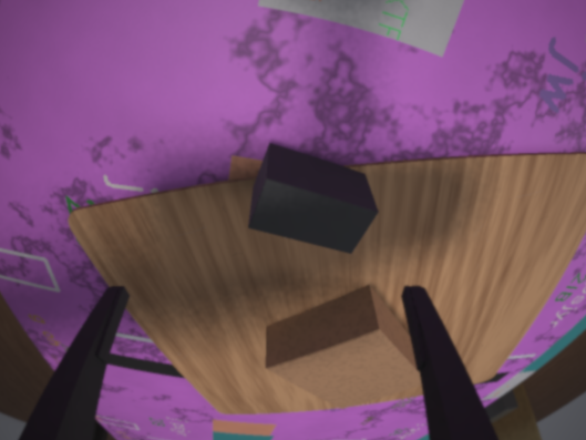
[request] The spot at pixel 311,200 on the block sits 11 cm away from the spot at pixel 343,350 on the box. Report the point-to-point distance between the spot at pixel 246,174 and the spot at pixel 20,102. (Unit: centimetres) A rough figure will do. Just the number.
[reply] 12
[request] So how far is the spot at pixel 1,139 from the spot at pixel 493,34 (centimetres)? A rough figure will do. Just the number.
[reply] 24
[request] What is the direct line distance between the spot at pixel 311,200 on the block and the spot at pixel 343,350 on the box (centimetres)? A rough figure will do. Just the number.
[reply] 11
